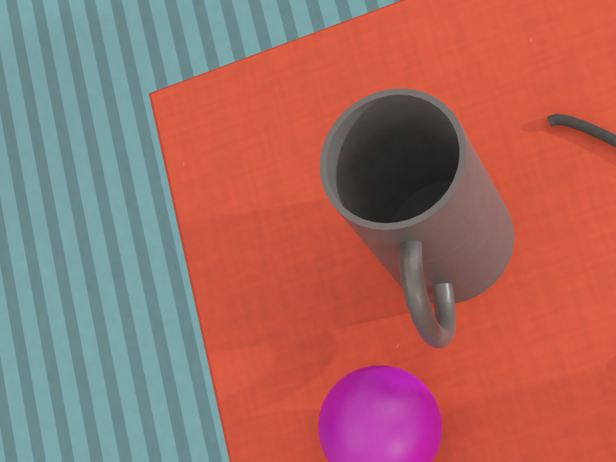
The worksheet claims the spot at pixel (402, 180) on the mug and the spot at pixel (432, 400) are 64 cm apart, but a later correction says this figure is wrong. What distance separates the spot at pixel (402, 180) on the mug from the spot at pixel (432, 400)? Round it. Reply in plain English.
Approximately 11 cm.
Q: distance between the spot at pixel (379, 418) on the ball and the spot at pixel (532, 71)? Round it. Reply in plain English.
~20 cm
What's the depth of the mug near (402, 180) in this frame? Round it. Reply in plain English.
Roughly 80 cm from the viewpoint.
